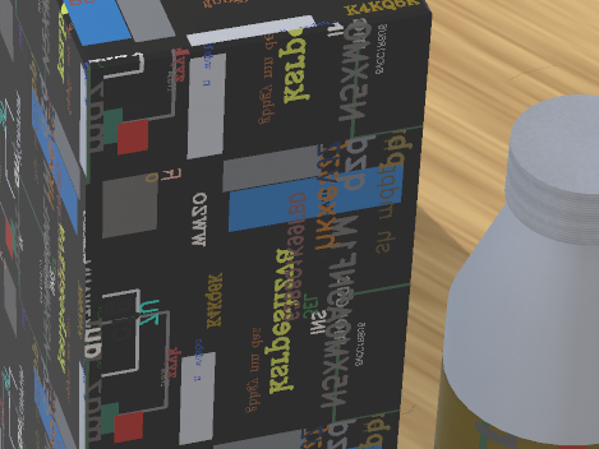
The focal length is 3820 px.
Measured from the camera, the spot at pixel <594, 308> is 742 mm away.
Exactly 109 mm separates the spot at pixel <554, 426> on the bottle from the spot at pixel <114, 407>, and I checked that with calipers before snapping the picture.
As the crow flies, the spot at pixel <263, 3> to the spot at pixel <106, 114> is 33 mm.
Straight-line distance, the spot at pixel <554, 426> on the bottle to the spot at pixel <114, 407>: 109 mm.
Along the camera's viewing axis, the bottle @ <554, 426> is 757 mm out.
